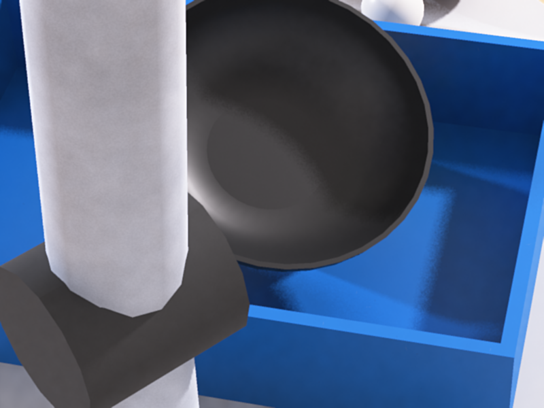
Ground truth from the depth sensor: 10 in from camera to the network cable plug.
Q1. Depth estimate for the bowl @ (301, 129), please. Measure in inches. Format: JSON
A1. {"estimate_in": 42.3}

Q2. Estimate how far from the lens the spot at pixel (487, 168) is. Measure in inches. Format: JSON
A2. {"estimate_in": 45}

